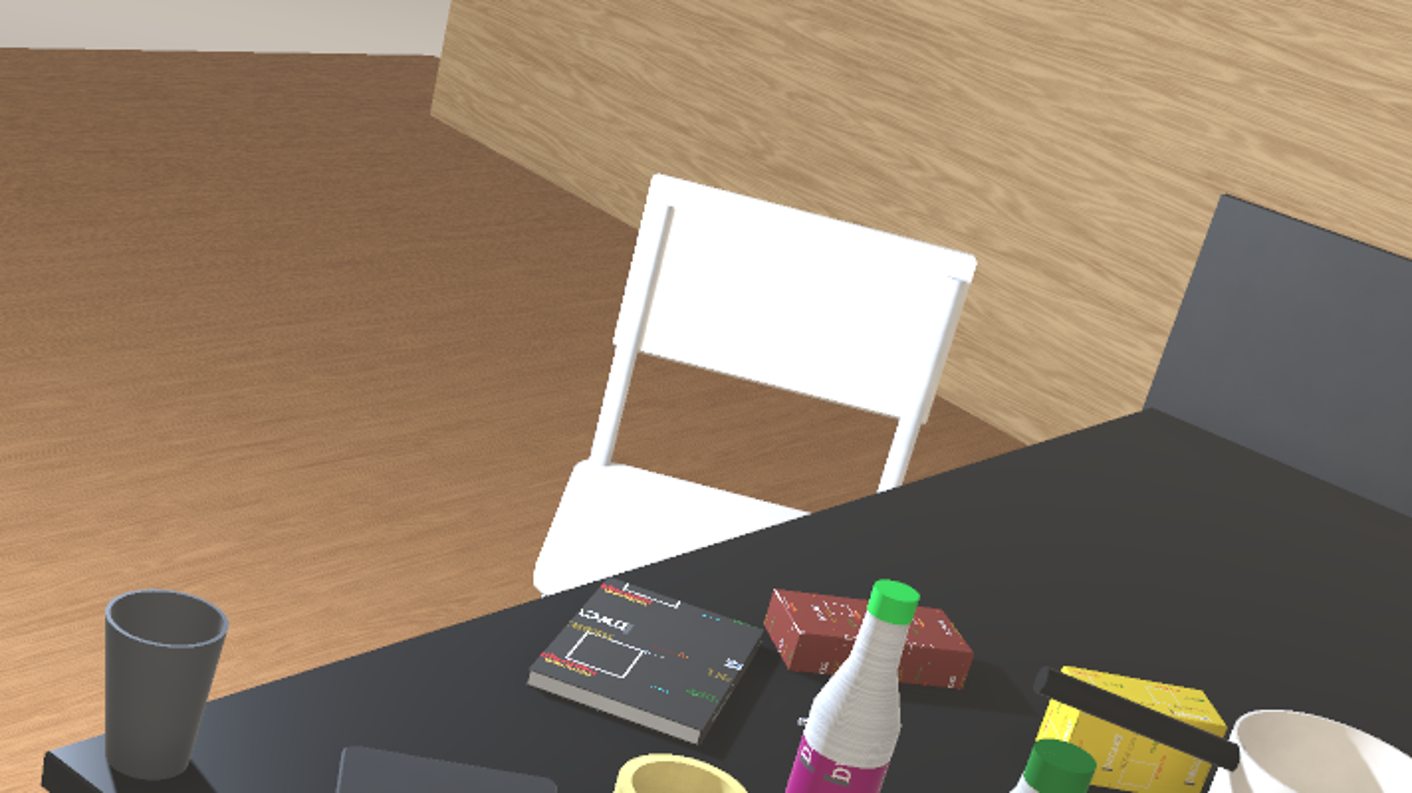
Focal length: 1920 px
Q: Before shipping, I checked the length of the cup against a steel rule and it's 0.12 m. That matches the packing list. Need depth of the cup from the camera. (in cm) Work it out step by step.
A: Physical size: about 12.0 cm (your figure)
Opposite edges: (166, 591), (166, 778)
Size in pixels = 778 - 591 = 187 px
Depth = focal length * physical size / size in pixels = 1920 * 12.0 / 187 = 123.2 cm
